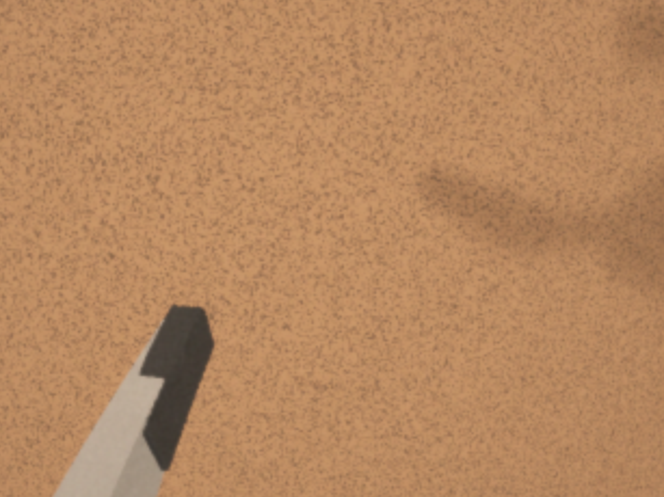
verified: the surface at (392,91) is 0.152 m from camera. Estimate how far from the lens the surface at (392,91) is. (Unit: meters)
No need to estimate: it's 0.152 m.

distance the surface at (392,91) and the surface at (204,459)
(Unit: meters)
I get 0.132 m.

